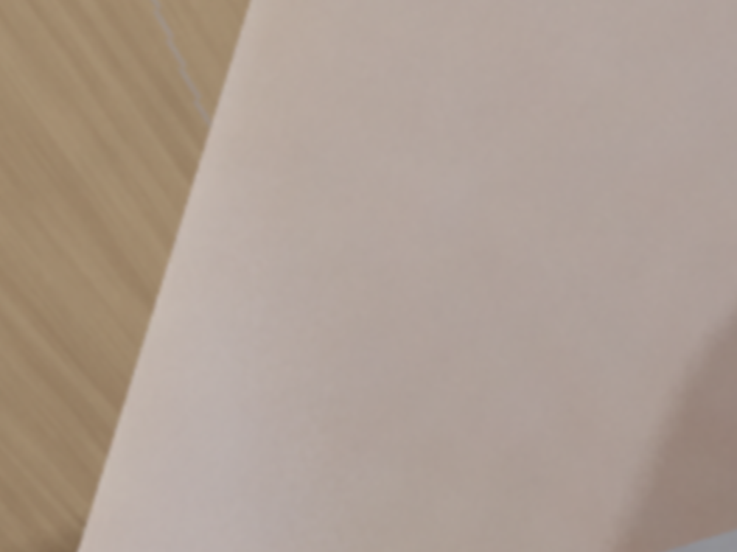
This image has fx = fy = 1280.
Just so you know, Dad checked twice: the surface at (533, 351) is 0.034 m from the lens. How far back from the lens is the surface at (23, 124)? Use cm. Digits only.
18.7
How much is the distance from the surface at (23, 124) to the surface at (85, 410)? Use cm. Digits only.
5.3
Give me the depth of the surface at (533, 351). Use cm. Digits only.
3.4
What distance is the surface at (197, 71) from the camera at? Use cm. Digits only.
18
